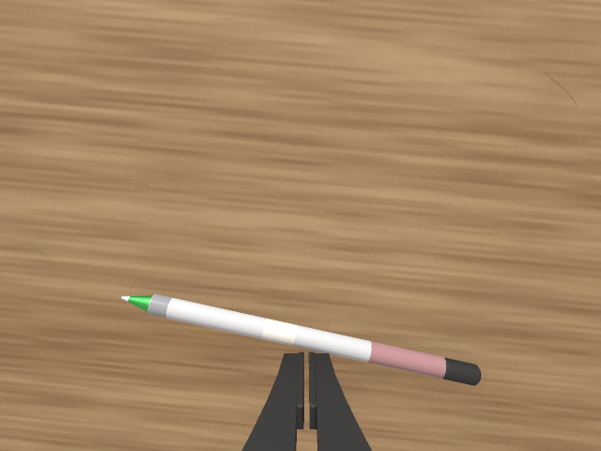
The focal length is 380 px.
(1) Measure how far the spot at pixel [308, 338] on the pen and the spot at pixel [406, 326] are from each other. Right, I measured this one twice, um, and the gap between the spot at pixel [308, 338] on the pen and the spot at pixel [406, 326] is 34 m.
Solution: Roughly 34 millimetres. The 34 m figure must have the wrong number or unit.
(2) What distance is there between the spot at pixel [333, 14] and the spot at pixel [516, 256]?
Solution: about 97 millimetres
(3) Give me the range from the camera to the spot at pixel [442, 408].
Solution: about 137 millimetres
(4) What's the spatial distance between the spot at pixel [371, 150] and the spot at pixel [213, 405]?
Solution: about 106 millimetres
